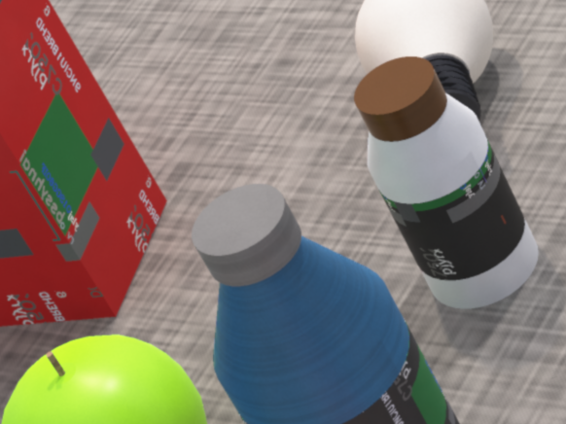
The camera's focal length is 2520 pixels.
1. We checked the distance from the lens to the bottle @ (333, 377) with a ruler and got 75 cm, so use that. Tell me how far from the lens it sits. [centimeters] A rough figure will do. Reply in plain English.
It's 75 cm away.
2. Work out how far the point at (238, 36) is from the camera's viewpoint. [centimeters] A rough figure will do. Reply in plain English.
The depth is 111 cm.
